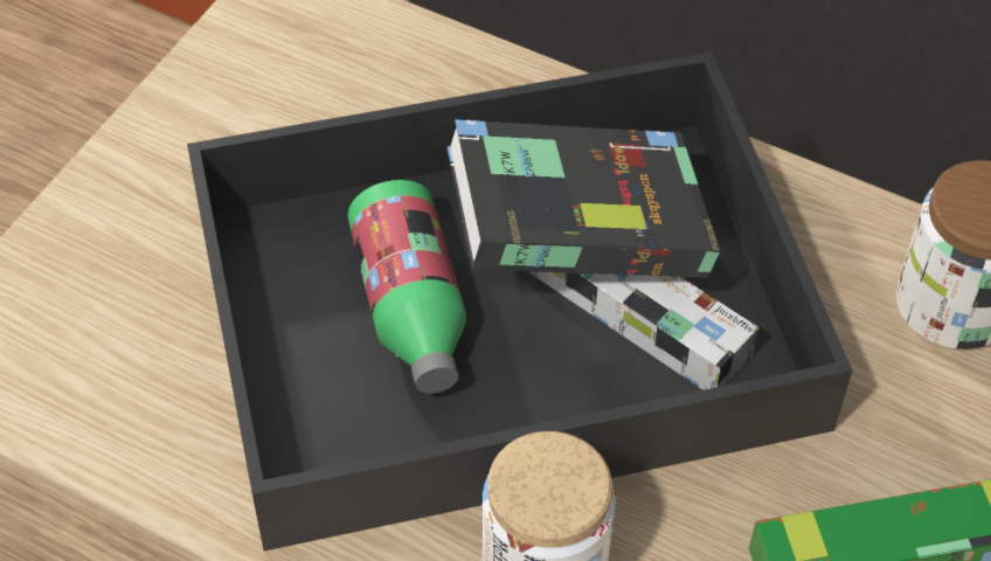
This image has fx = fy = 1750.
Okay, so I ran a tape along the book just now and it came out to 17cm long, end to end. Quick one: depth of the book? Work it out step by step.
Actual size ≈ 17.0 cm (your figure)
Edge pixels: (457, 194), (703, 203)
Apparent size = √((703 − 457)² + (203 − 194)²) = 246 px
Depth = focal length × actual size ÷ apparent size = 1750 × 17.0 ÷ 246 = 120.9 cm
